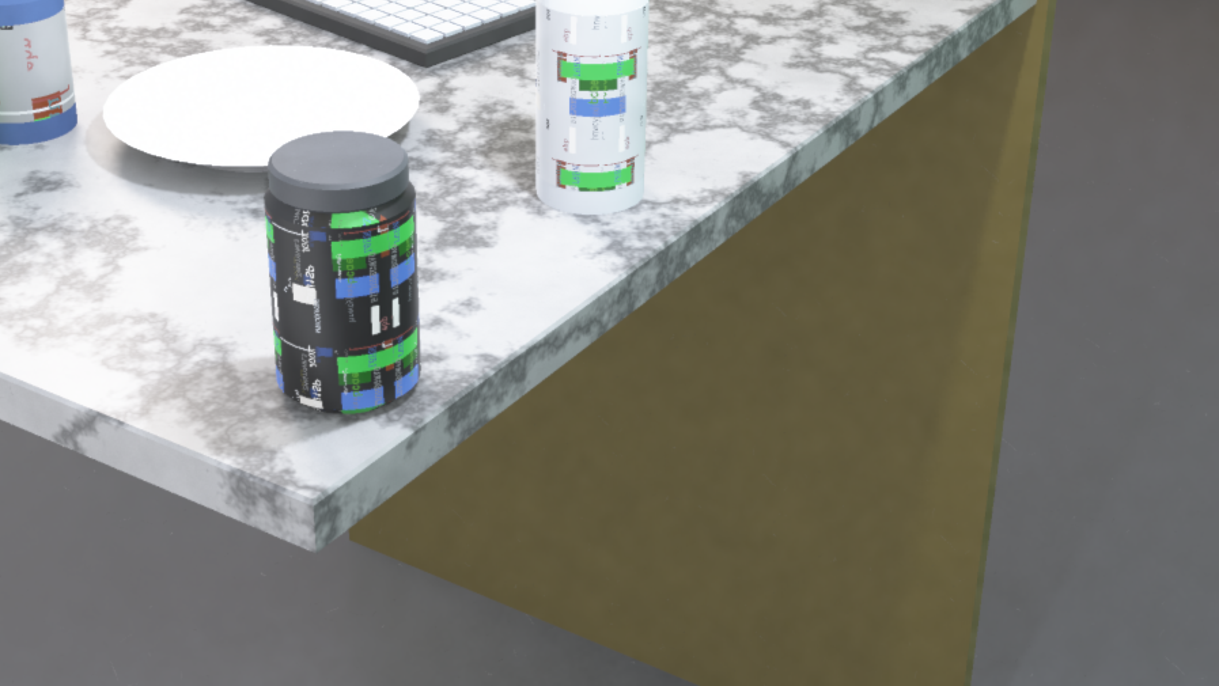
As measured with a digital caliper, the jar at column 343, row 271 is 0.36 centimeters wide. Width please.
0.36 centimeters can't be right. It looks like about 6.9 centimeters.
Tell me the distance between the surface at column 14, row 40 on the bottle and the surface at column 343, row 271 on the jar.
40 centimeters
